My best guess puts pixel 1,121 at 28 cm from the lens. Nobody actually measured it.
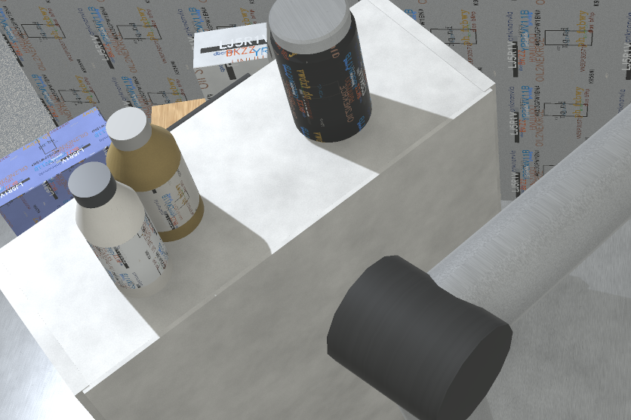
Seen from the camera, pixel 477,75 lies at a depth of 88 cm.
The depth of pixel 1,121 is 274.3 cm.
